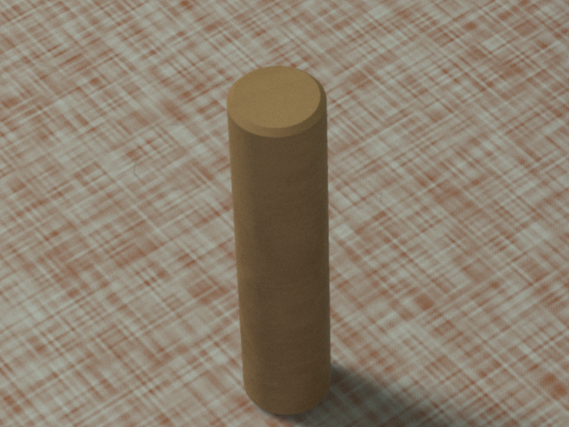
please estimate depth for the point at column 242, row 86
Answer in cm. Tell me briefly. 42.4 centimetres, roughly.
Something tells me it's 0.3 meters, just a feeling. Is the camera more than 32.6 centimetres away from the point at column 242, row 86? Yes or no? yes
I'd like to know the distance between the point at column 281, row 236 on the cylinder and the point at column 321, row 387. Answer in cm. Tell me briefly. The distance is about 5.2 centimetres.
